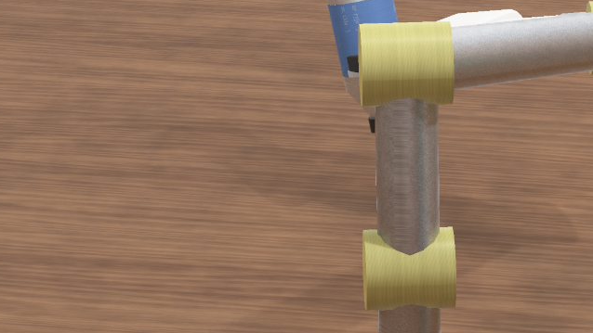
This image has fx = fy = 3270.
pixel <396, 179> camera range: 7.9 feet
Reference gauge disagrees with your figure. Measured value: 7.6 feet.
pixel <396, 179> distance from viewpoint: 7.6 feet
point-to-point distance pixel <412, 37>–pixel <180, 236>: 1.9 feet
